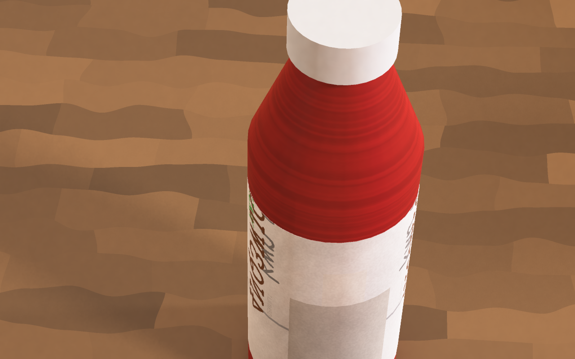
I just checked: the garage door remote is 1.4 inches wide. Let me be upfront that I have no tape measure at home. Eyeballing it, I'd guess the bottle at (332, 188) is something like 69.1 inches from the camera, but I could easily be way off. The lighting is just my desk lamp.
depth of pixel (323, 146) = 14.6 inches.
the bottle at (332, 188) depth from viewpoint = 14.8 inches.
